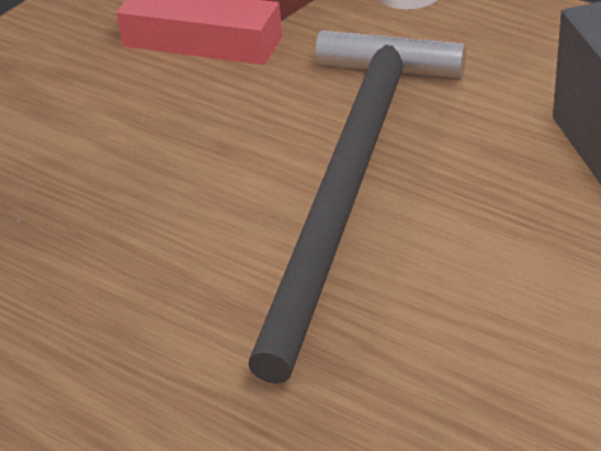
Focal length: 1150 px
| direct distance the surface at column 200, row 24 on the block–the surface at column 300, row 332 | 32 cm. |
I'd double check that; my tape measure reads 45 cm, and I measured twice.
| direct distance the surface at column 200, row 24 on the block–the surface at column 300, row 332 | 45 cm. |
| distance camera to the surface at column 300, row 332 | 90 cm. |
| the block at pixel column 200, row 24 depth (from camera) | 122 cm. |
